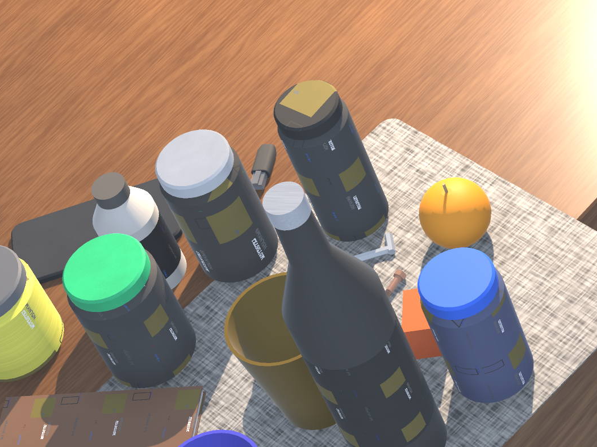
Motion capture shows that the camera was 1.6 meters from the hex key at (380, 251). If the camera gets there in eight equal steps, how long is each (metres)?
0.2 meters.

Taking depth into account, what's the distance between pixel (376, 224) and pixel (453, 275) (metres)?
Approx. 0.2 meters.

